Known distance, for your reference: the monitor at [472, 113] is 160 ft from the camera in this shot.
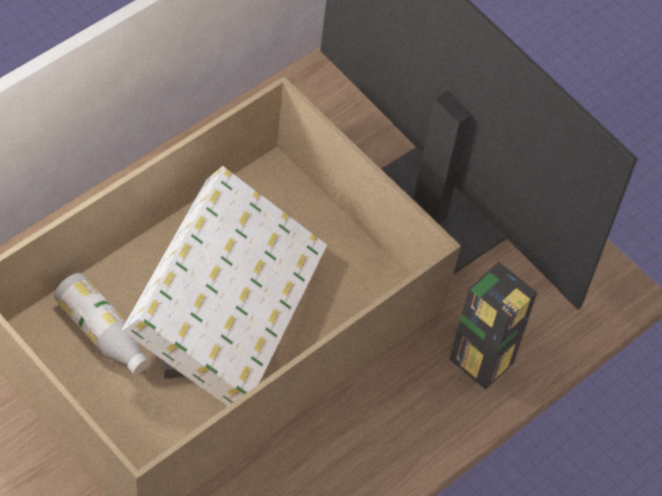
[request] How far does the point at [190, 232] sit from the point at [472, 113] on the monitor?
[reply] 1.5 ft
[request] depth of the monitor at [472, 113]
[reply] That 160 ft doesn't fit this picture. I'd estimate 8.8 ft.
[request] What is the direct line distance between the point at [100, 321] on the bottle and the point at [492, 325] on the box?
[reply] 1.9 ft
